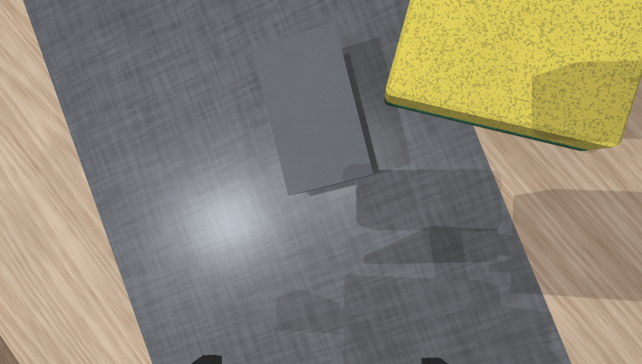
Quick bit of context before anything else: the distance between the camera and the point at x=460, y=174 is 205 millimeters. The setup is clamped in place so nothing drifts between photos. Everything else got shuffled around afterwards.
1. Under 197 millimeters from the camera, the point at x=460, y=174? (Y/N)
N
